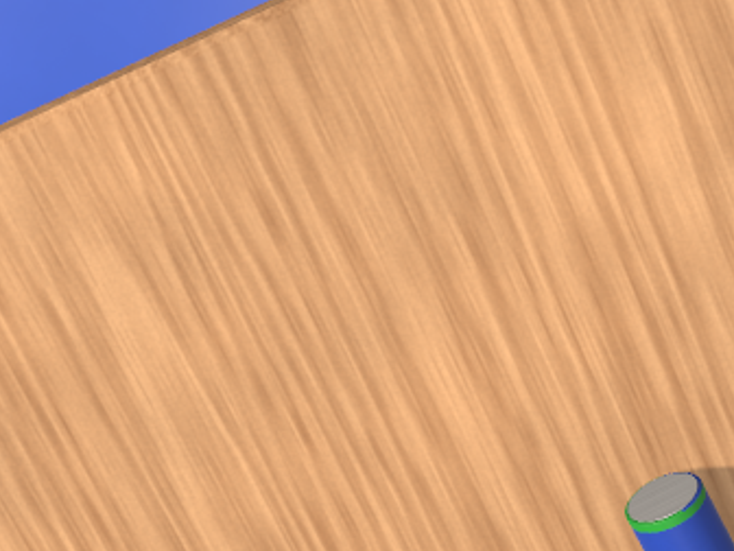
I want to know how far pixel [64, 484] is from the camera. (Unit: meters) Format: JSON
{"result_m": 0.227}
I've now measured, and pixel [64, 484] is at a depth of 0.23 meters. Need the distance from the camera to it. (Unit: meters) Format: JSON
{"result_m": 0.23}
